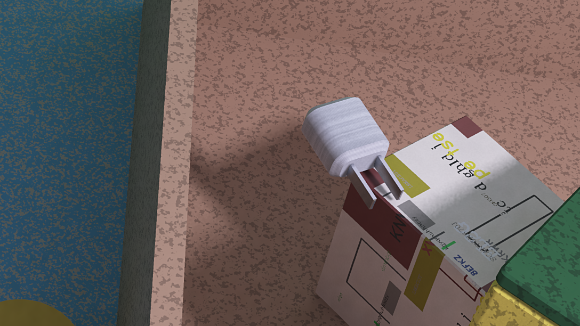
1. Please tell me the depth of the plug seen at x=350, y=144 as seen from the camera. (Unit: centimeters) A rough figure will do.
74
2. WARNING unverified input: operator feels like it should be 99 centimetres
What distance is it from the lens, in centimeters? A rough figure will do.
74
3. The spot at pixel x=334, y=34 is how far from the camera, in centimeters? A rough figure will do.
91
